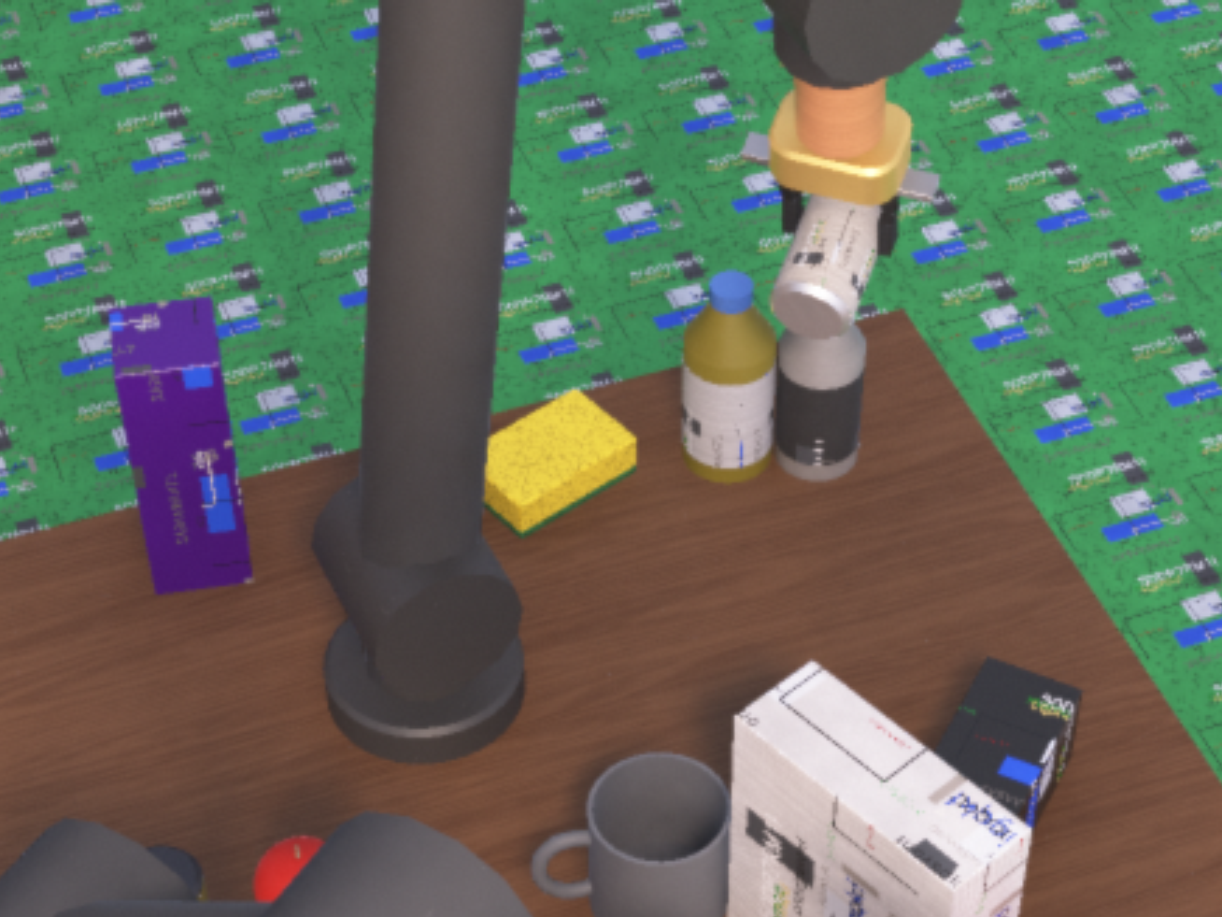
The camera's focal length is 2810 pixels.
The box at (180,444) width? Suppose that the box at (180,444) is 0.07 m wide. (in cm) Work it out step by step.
True span = 7.0 cm (your figure)
There's nothing to calculate: the width is 7.0 cm.
